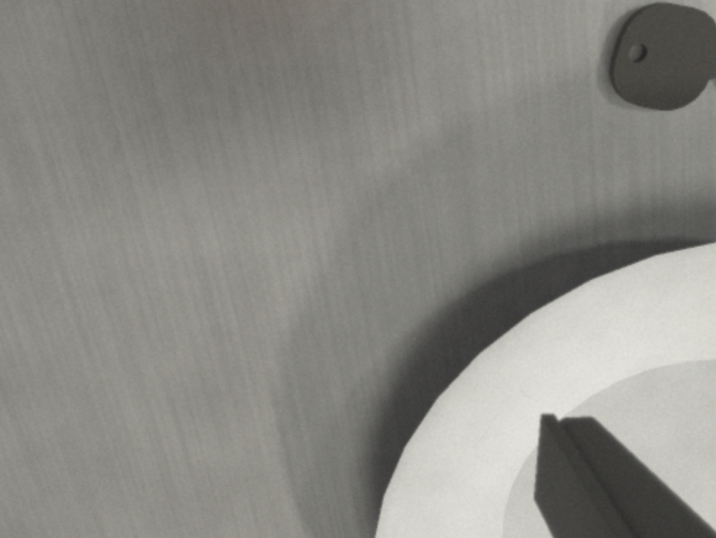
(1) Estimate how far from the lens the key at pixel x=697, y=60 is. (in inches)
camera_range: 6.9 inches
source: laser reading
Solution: 6.9 inches
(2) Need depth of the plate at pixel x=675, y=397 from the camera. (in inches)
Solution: 7.9 inches
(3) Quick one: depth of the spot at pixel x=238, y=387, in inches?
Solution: 7.6 inches
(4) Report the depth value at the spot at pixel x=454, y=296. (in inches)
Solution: 7.5 inches
